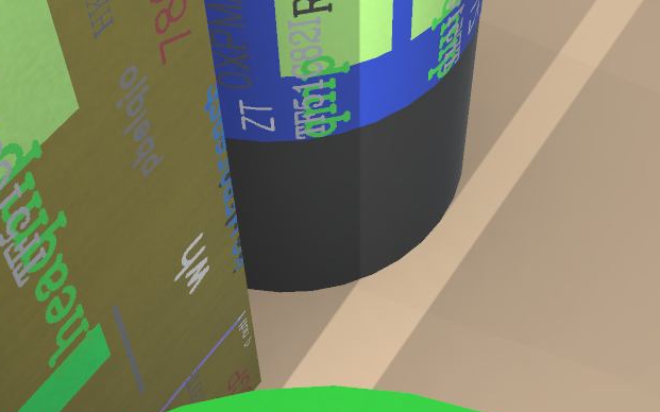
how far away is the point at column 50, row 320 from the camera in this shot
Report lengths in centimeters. About 13.1 cm.
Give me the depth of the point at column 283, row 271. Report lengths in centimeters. Estimated at 19.9 cm.
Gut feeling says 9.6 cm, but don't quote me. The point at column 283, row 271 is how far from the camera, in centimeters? That's 19.9 cm.
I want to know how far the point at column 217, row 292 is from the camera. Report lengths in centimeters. Maybe 16.4 cm.
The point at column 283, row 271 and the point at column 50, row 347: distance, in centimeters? About 7 cm.
